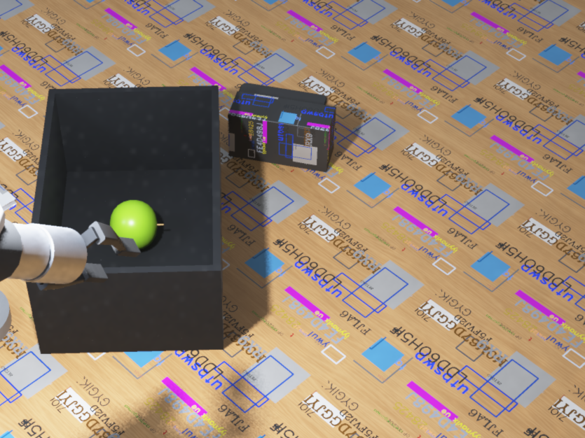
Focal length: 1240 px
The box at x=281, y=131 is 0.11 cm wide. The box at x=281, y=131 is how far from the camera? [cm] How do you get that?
0.11 cm can't be right, so I'll go by the picture.
Physical size ≈ 10.7 cm
Opposite edges: (275, 163), (285, 99)
Size in the image = √((285 − 275)² + (163 − 99)²) = 65 px
Depth = focal length × physical size / size in the image = 1240 × 10.7 / 65 = 204.1 cm
